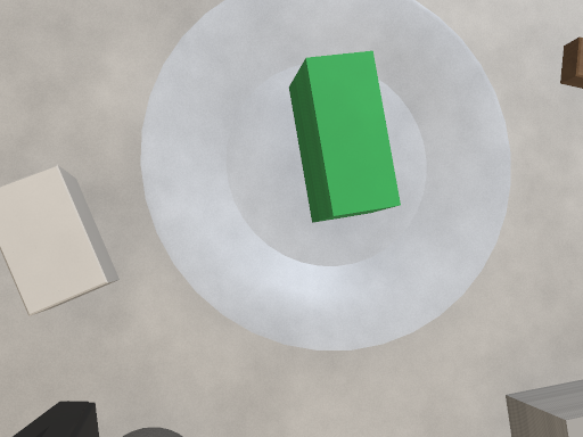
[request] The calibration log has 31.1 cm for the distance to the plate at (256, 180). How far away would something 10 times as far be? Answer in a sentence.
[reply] That comes to 311 cm.
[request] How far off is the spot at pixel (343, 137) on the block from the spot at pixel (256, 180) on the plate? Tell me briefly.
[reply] 6.2 cm
